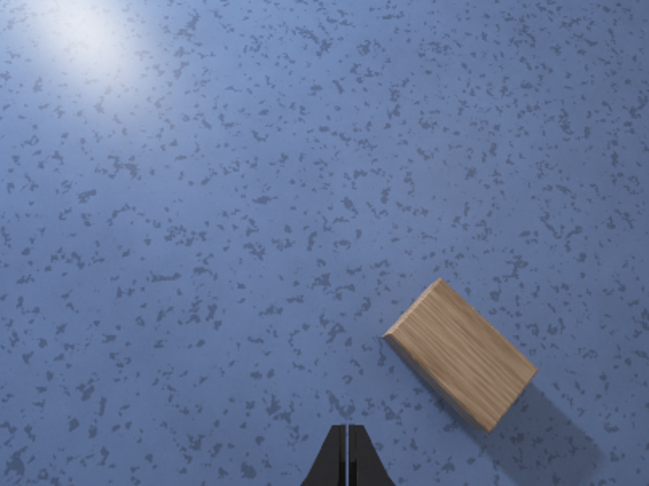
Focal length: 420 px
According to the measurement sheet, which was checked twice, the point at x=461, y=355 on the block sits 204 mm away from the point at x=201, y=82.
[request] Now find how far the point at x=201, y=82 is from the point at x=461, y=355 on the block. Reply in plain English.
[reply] Based on your figure, 204 mm.
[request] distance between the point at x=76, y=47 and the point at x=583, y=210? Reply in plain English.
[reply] I get 305 mm.
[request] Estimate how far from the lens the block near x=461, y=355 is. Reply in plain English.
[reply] The depth is 187 mm.
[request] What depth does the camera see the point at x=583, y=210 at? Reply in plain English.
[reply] 231 mm.
